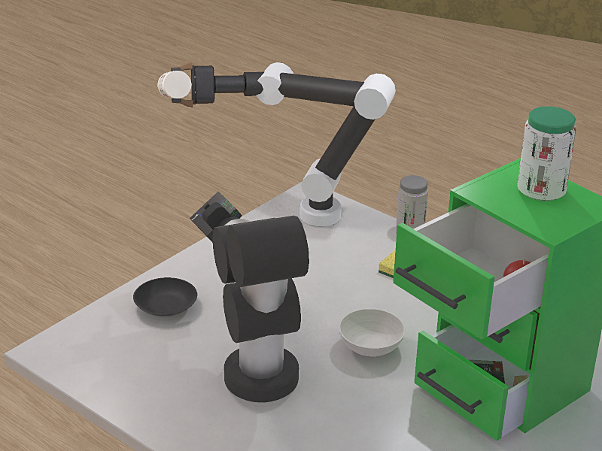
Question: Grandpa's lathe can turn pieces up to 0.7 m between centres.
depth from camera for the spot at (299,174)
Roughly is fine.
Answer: 4.5 m

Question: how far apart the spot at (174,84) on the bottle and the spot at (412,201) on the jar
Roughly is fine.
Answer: 0.6 m

